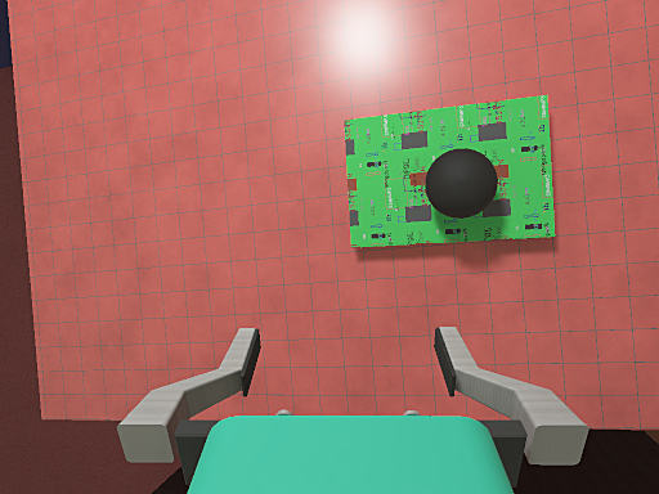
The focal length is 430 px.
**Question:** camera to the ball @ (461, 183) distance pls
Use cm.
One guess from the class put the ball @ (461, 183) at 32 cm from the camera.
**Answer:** 37.7

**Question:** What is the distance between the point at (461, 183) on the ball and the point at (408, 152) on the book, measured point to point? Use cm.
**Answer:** 9.3

